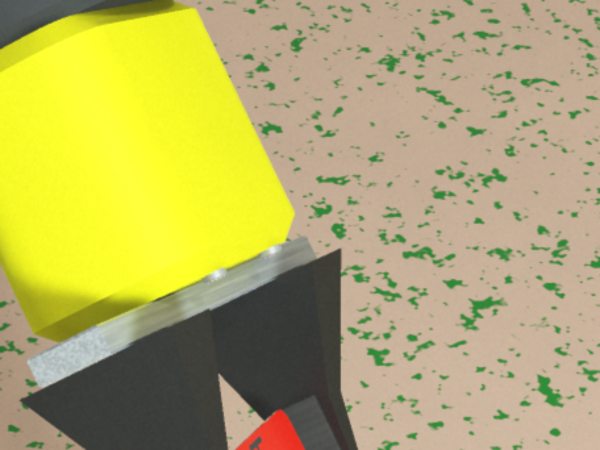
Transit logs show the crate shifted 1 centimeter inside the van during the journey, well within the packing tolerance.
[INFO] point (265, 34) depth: 99.9 centimeters.
